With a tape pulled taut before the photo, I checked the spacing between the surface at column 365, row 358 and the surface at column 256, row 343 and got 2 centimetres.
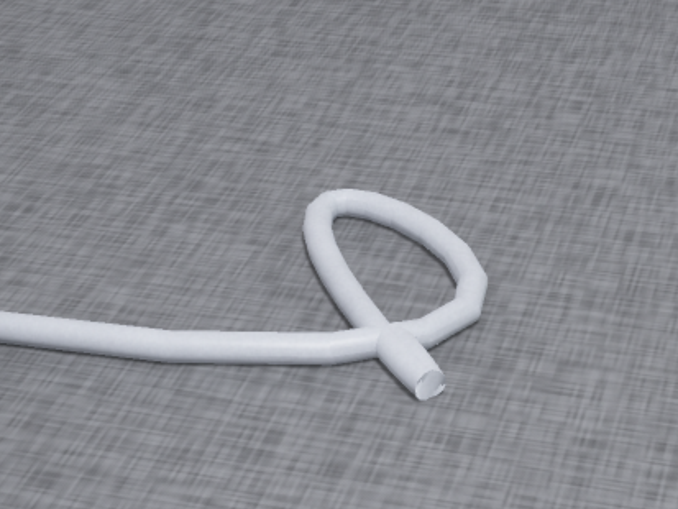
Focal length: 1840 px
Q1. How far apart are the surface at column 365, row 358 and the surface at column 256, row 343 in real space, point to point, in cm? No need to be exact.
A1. 2 centimetres

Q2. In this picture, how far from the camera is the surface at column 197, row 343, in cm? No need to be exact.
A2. 33 centimetres

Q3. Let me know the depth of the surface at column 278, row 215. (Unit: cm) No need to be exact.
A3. 39 centimetres

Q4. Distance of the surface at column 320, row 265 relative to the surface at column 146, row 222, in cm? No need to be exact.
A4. 5 centimetres

